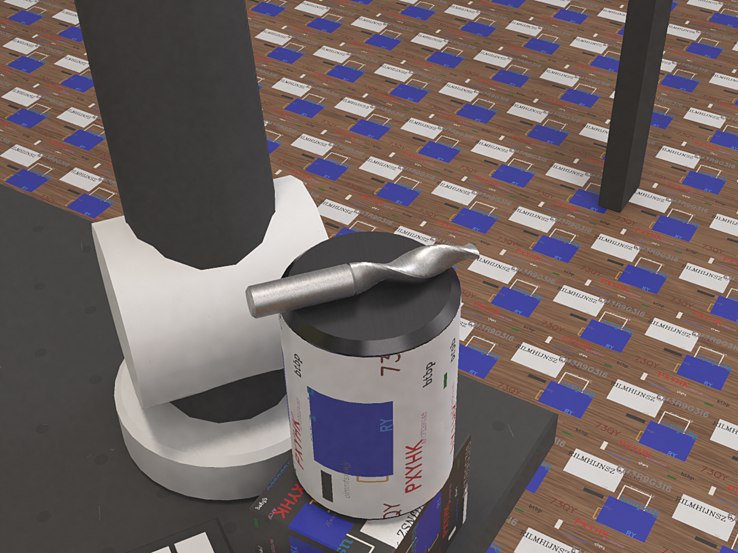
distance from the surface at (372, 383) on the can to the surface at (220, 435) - 0.17 m
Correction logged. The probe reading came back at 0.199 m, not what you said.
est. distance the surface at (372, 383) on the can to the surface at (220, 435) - 0.199 m
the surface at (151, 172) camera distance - 0.576 m
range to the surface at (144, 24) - 0.535 m
